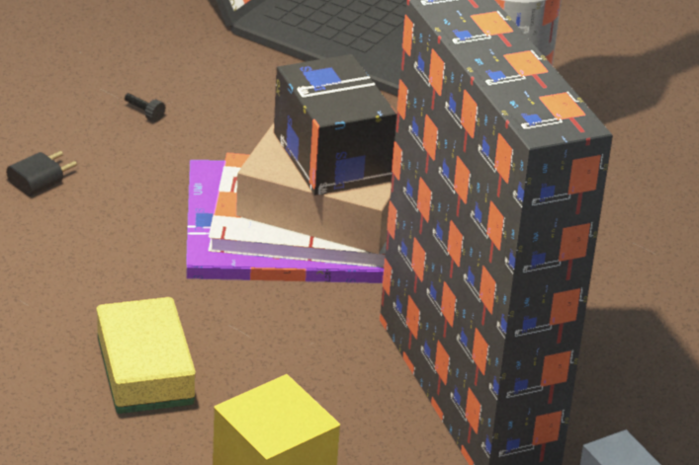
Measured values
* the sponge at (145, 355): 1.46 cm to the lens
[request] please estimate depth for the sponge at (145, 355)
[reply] About 1.46 meters, going by the photo. Is 1.46 cm a typo?
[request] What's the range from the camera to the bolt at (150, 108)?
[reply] approximately 1.76 meters
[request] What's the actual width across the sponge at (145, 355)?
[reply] approximately 0.06 meters
